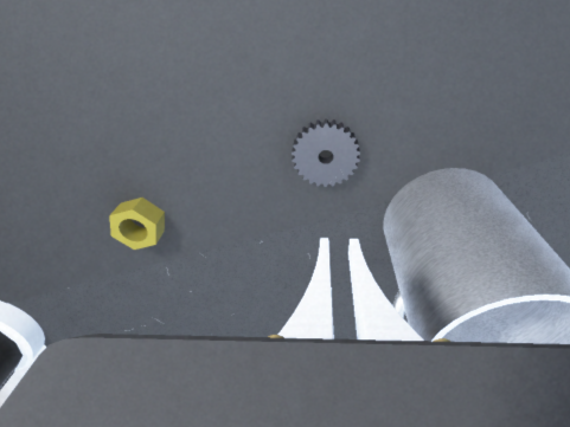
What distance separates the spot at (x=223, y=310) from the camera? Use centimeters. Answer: Its depth is about 32.8 centimeters.
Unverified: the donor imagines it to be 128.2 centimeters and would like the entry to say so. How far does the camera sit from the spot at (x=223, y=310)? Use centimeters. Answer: 32.8 centimeters, roughly.
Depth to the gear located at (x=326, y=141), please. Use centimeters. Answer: 21.8 centimeters.
